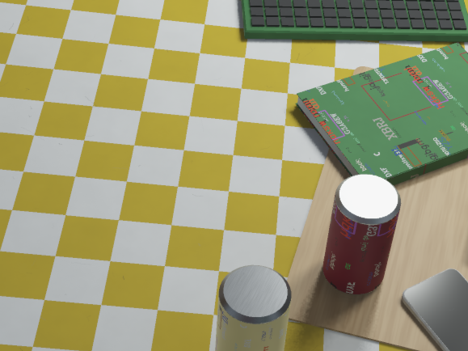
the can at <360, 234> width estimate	6.5 centimeters
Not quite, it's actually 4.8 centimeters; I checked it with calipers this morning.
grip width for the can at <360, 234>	4.8 centimeters
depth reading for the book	99.8 centimeters
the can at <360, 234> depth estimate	81.5 centimeters
